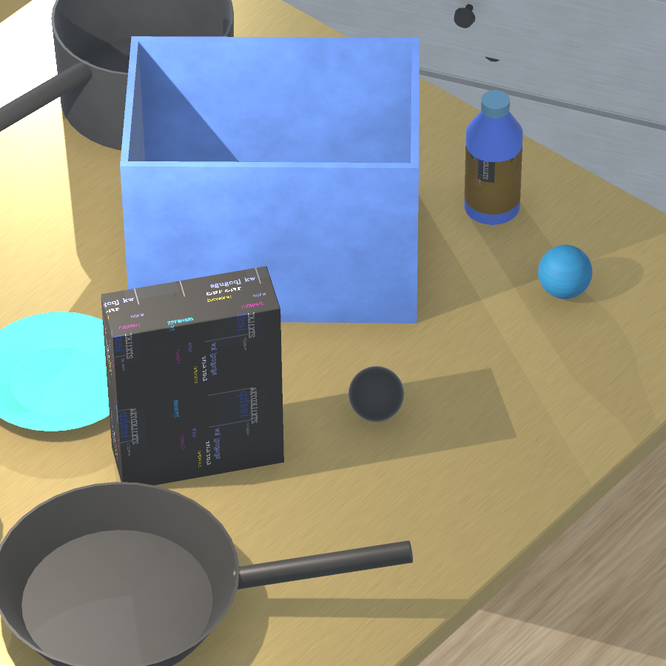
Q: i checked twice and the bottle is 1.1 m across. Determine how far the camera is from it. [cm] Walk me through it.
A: 1.1 m can't be right, so I'll go by the picture.
True size: about 5.9 cm
Edges: (466, 156), (521, 158)
Size in pixels = sqrt((521 - 466)^2 + (158 - 156)^2) = 55 px
Focal length: about 3670 px
Depth = focal length * true size / size in pixels = 3670 * 5.9 / 55 = 393.7 cm
